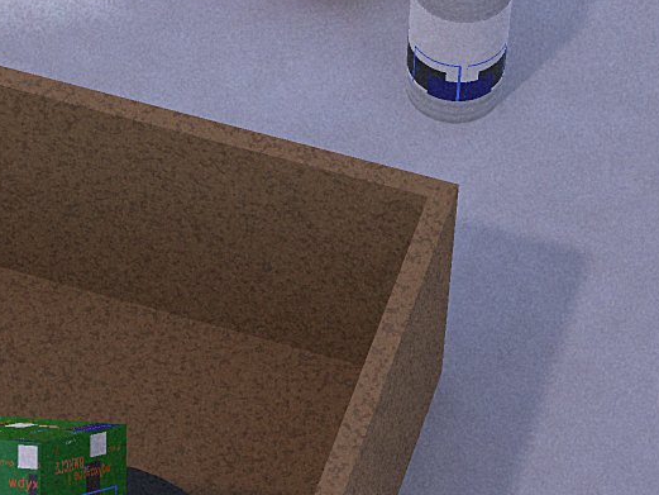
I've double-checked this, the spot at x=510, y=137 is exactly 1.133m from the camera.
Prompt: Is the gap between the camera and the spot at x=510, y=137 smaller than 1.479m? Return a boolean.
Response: true

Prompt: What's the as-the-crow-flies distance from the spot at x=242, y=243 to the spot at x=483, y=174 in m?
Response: I get 0.148m.

